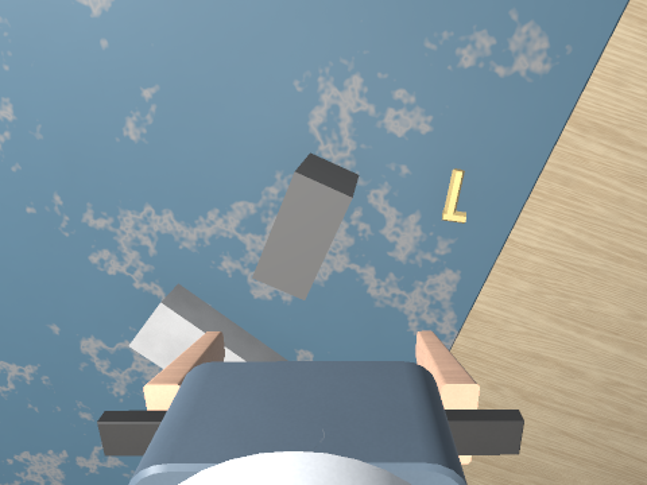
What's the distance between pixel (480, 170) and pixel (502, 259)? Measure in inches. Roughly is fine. 29 in
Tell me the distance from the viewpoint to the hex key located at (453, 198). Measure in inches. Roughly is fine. 14 in
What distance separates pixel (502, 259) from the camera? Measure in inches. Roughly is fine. 40 in
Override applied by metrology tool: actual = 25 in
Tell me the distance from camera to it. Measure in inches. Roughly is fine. 25 in
